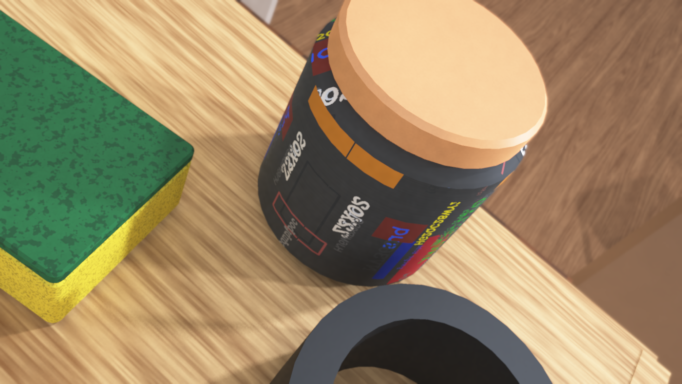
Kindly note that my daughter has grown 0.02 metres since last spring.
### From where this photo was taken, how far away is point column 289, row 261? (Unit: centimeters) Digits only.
27.2

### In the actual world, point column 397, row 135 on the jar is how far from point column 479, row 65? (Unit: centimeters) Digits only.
4.7

